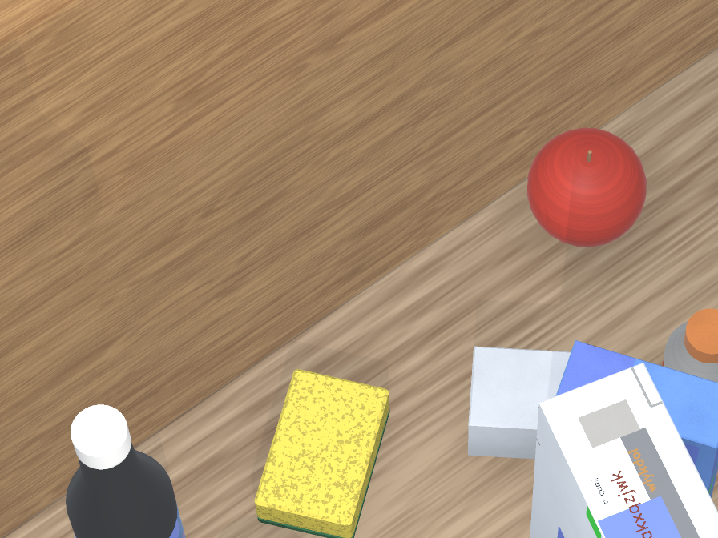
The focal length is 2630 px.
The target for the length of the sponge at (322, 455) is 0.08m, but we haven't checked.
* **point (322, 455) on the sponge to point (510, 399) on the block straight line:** 0.12m
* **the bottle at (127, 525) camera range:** 1.44m
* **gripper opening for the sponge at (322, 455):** 0.06m
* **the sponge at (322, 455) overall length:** 0.1m
